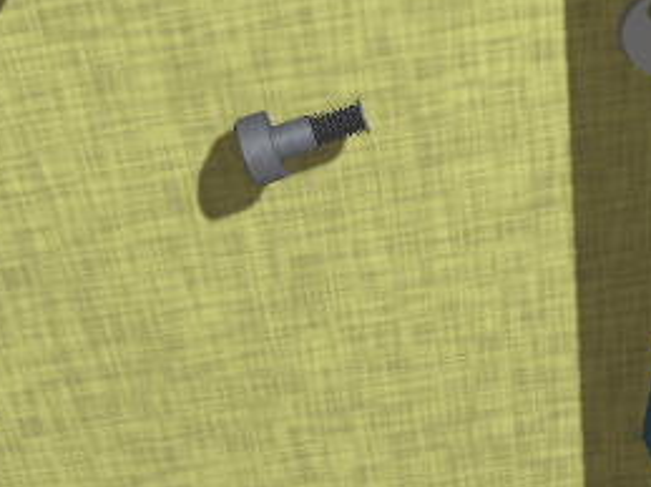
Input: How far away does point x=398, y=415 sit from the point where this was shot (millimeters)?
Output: 266 mm.
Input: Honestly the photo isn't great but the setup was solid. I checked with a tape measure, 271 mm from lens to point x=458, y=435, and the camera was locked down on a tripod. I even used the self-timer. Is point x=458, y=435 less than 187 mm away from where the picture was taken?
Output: No.
